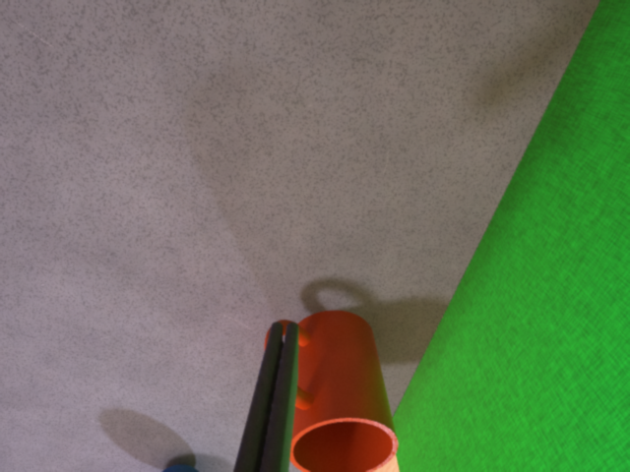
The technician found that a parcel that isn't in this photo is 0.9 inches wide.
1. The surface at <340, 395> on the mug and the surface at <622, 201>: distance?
approx 20.2 inches
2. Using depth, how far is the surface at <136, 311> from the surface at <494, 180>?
That's roughly 9.9 inches.
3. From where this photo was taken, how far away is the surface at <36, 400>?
Its depth is about 12.8 inches.
